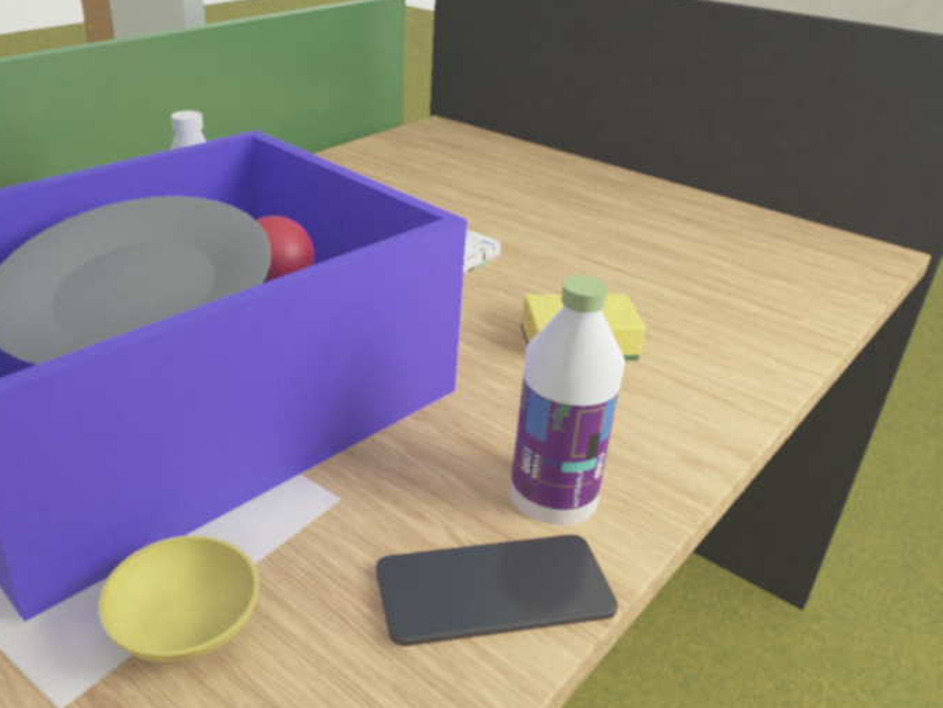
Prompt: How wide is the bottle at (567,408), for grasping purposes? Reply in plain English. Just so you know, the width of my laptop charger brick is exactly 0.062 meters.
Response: Maybe 0.067 meters.

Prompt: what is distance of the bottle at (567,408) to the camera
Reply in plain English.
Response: It's roughly 0.587 meters from the lens.

